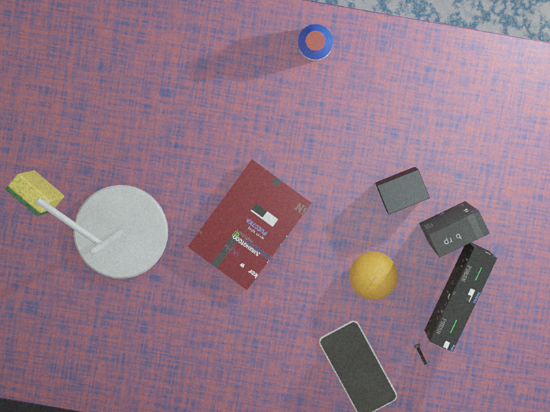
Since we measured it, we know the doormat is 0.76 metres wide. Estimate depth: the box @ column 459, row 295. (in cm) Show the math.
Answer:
Actual size: about 16.9 cm
Edge pixels: (437, 344), (482, 248)
Size in the image = sqrt((482 - 437)^2 + (344 - 248)^2) = 106 px
Focal length: about 1210 px
Depth = focal length * actual size / size in the image = 1210 * 16.9 / 106 = 192.9 cm
